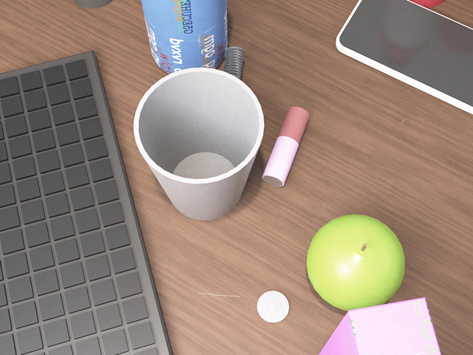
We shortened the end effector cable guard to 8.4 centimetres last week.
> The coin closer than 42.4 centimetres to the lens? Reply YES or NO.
NO
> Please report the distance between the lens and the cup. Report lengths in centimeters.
Around 54.7 centimetres
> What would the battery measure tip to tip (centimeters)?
Around 6.7 centimetres
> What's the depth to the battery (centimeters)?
Around 55 centimetres
